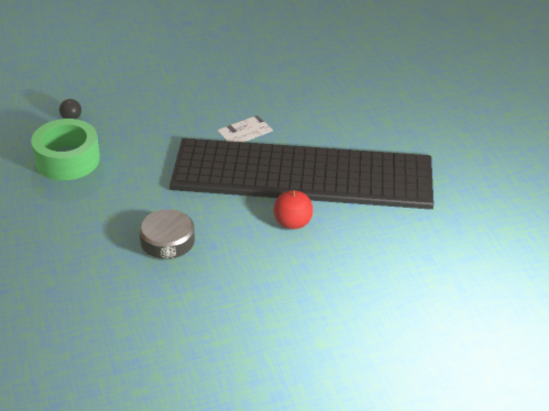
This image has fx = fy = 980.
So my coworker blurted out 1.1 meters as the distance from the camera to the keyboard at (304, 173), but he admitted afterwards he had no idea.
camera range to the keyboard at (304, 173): 1.6 meters
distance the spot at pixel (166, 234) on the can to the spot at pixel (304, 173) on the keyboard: 0.3 meters
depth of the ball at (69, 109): 1.7 meters
